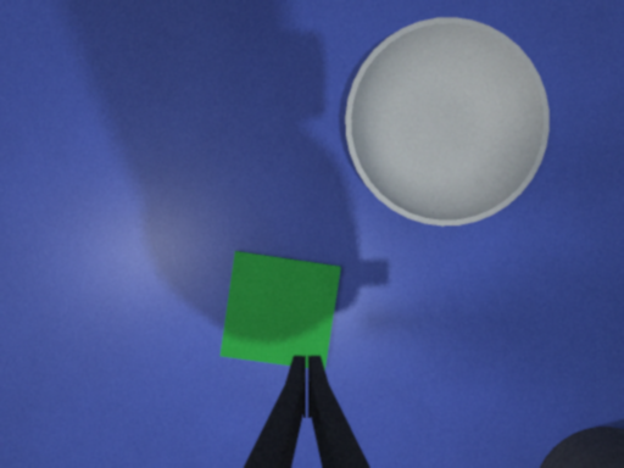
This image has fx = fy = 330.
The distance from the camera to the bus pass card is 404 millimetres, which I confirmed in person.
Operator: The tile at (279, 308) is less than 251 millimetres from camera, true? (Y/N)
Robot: Y
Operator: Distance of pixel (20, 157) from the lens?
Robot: The camera is 197 millimetres from pixel (20, 157).
